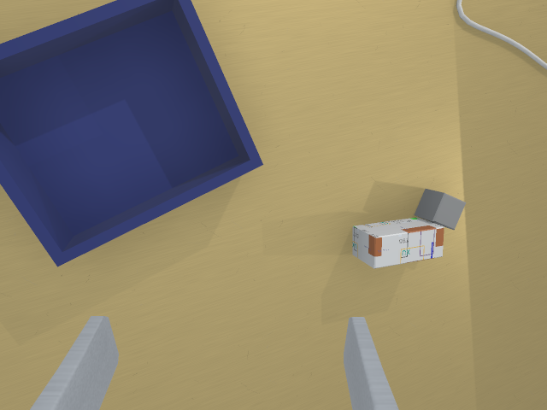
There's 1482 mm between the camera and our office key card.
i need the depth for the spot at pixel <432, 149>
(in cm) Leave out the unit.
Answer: 34.8
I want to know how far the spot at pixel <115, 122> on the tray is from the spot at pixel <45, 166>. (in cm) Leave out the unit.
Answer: 5.4
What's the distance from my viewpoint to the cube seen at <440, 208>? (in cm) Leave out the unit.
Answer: 33
